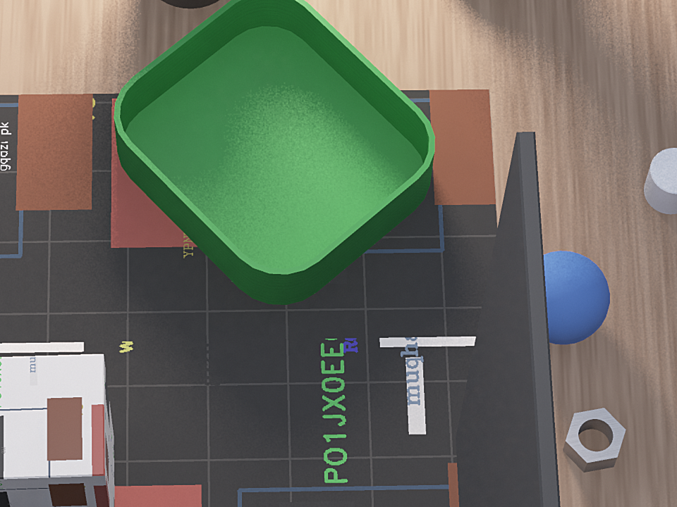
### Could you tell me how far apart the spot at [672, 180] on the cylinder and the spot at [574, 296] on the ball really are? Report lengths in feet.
0.4 feet

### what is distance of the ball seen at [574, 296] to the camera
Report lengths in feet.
5.2 feet

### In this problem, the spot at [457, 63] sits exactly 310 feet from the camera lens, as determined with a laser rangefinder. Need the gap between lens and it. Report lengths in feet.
310 feet can't be right. It looks like about 5.7 feet.

